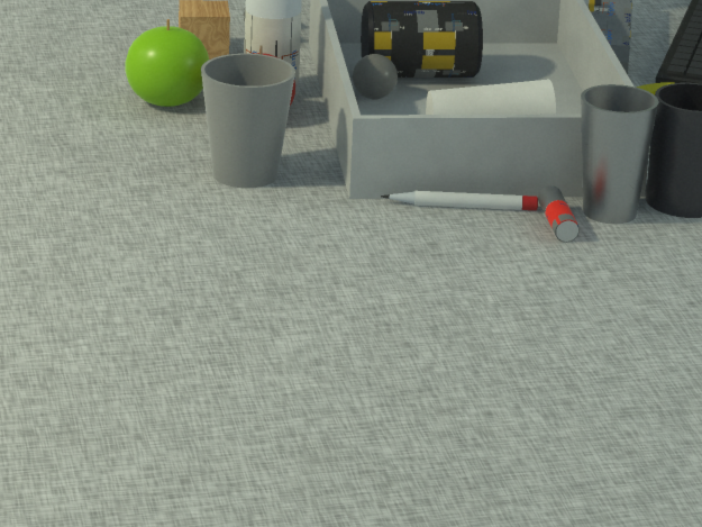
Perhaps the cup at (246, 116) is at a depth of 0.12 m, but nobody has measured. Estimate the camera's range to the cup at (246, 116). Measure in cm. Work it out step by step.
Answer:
Physical span ≈ 11.9 cm
Edge pixels: (248, 54), (248, 187)
Span in the image = 187 − 54 = 133 px
Focal length ≈ 2400 px
Depth = focal length × physical span ÷ span in the image = 2400 × 11.9 ÷ 133 = 214.7 cm
